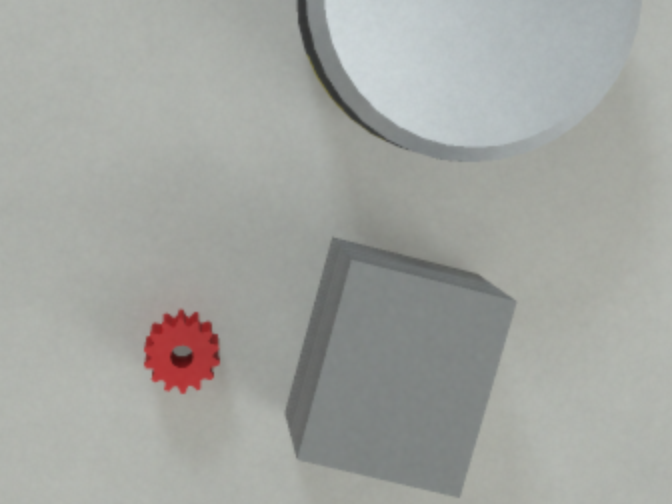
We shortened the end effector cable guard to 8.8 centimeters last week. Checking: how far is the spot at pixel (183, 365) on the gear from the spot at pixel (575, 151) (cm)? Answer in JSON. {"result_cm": 12.6}
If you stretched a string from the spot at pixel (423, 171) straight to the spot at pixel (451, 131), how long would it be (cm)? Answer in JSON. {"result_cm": 3.7}
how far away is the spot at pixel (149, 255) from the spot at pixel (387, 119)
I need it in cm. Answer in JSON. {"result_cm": 8}
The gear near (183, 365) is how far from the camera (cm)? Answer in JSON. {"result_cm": 31.3}
